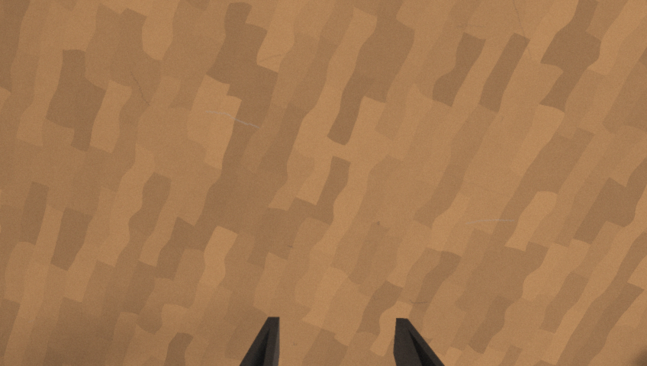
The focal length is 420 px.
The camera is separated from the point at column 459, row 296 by 7.5 inches.
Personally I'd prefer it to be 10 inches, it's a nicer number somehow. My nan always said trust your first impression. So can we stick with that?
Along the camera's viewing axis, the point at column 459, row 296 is 7.5 inches out.
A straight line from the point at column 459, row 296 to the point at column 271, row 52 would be 5.3 inches long.
